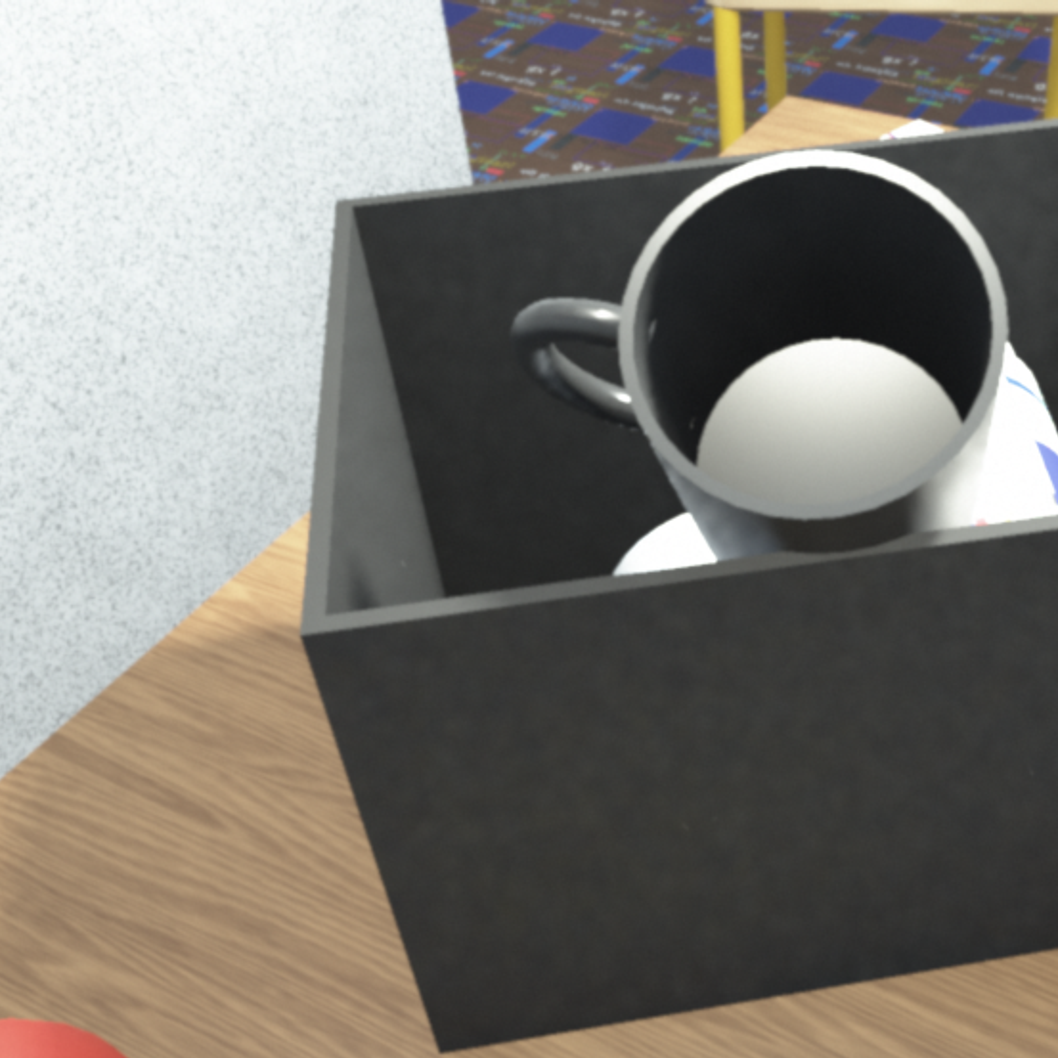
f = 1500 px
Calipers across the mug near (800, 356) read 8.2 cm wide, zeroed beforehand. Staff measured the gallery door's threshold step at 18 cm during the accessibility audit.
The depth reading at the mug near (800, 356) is 42.5 cm.
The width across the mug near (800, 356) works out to 8.2 cm.
